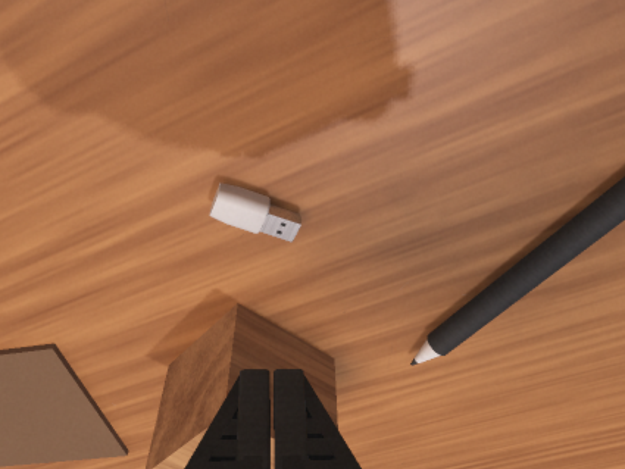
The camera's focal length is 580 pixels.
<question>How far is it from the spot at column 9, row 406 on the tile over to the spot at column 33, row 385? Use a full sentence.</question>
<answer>Measured point to point, the spot at column 9, row 406 on the tile and the spot at column 33, row 385 are 2.3 centimetres apart.</answer>
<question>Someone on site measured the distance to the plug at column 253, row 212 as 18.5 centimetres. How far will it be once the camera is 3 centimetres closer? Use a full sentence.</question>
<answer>It works out to 15.5 centimetres.</answer>
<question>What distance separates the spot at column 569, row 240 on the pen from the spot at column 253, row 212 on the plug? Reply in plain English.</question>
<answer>Straight-line distance, the spot at column 569, row 240 on the pen to the spot at column 253, row 212 on the plug: 10.4 centimetres.</answer>
